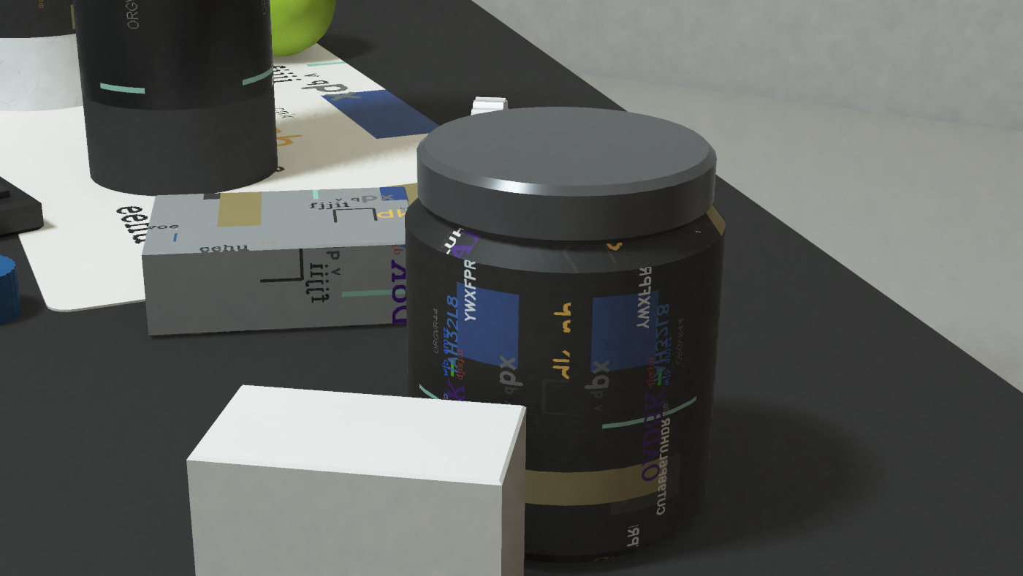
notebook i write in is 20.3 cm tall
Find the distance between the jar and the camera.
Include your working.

Physical size ≈ 8.1 cm
Edge pixels: (407, 334), (717, 334)
Size in pixels = 717 - 407 = 310 px
Focal length ≈ 1470 px
Depth = focal length · physical size / size in pixels = 1470 · 8.1 / 310 = 38.4 cm
